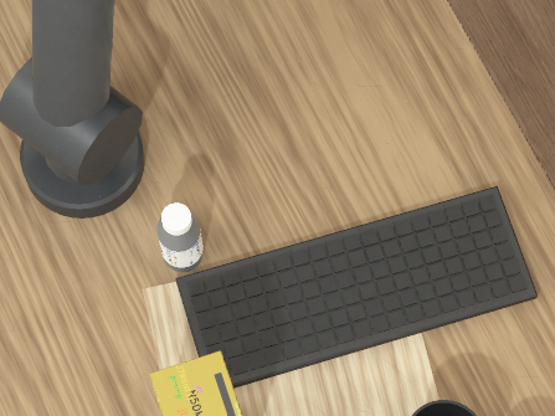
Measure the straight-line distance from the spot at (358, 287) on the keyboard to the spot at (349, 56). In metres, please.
0.28 m

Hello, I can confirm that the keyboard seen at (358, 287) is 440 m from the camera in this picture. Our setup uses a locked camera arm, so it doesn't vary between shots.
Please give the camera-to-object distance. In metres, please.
I think there's been a mix-up: it looks like 1.89 m, not 440 m.

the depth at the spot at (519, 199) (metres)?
1.94 m

